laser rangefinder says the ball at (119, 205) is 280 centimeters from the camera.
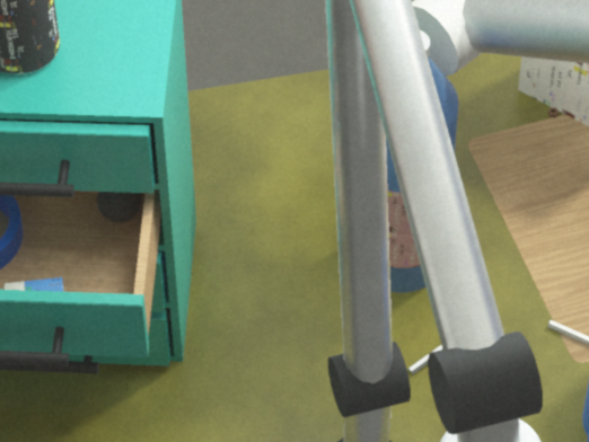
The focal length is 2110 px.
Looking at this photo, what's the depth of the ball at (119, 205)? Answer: 280 centimeters.
